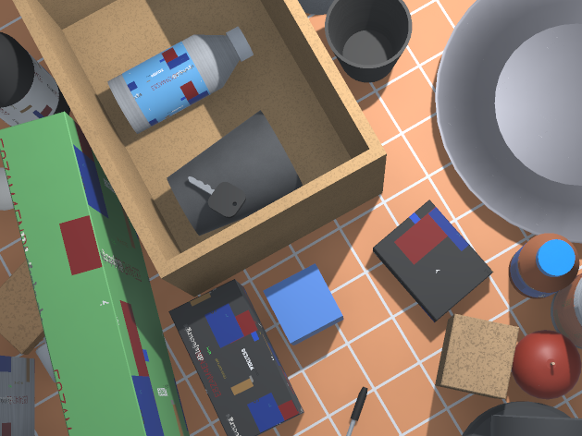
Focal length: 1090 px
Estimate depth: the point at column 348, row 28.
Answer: 101.6 centimetres
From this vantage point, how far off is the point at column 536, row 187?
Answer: 99.7 centimetres
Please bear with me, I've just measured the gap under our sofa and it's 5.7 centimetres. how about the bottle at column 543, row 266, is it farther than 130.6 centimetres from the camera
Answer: No
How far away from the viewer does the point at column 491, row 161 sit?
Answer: 100 centimetres
